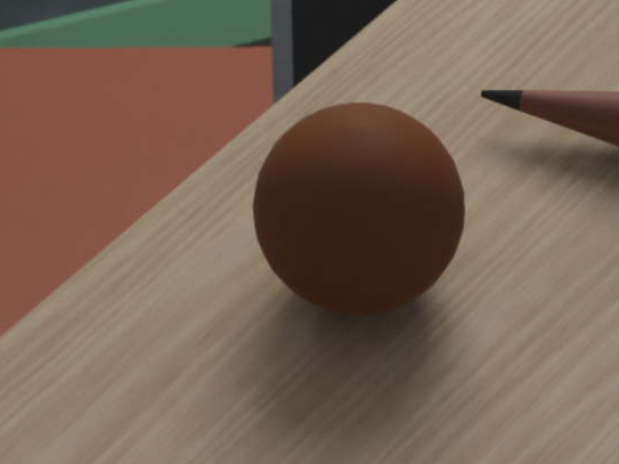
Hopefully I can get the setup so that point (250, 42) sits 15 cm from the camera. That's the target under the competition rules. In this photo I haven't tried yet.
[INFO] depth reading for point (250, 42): 269 cm
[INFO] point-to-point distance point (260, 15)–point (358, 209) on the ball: 208 cm
